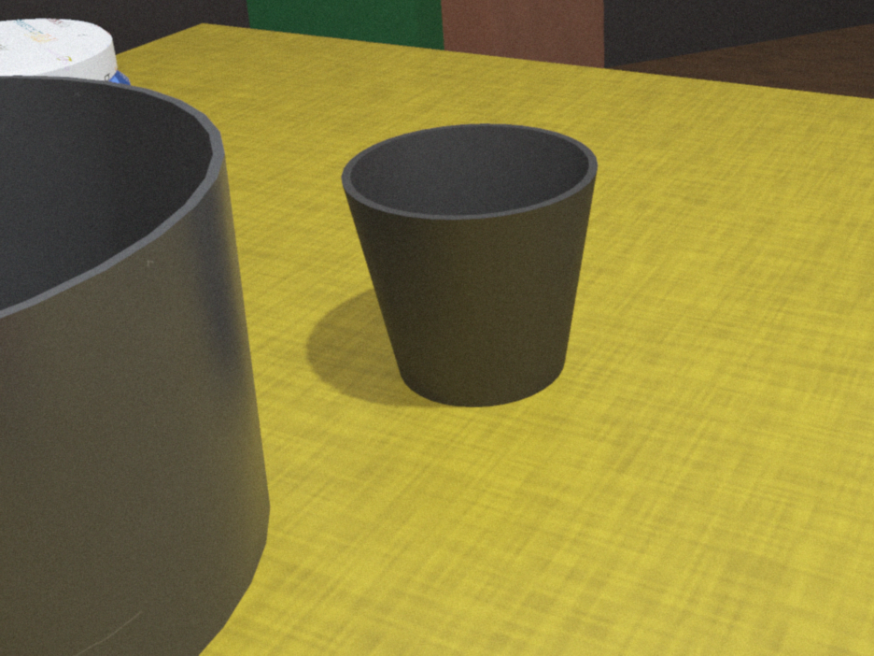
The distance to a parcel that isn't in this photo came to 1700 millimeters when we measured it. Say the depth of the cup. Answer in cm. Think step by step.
True span ~ 7.4 cm
Opposite edges: (375, 293), (586, 229)
Span in pixels = sqrt((586 - 375)**2 + (293 - 229)**2) = 220 px
Focal length ~ 1170 px
Distance = focal length * true span / span in pixels = 1170 * 7.4 / 220 = 39.4 cm
